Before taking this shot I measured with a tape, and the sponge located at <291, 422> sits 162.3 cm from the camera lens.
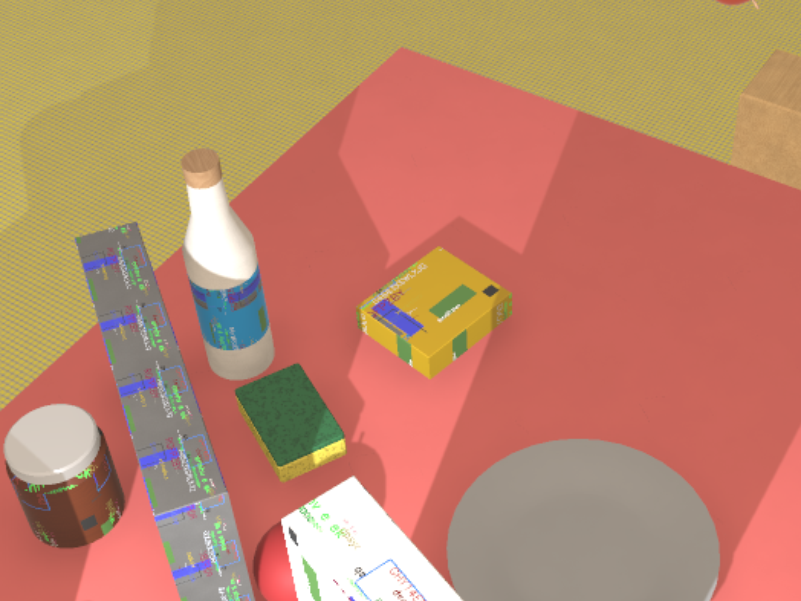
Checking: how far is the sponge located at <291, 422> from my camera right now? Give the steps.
Depth ≈ 162.3 cm (as stated)
No estimate is needed, so the answer is 162.3 cm.
